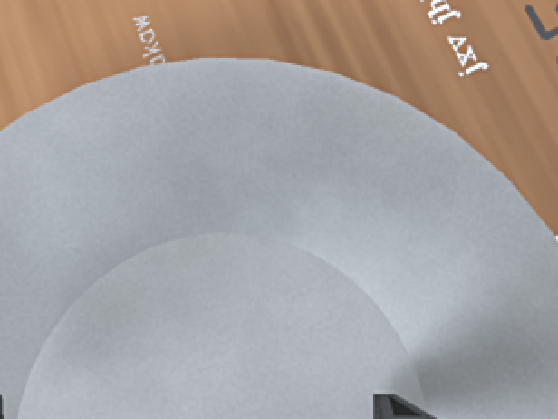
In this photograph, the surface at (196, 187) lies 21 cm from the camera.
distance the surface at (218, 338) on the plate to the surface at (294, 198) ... 4.5 cm.
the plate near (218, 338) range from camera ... 20.7 cm.
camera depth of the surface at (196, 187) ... 21 cm.
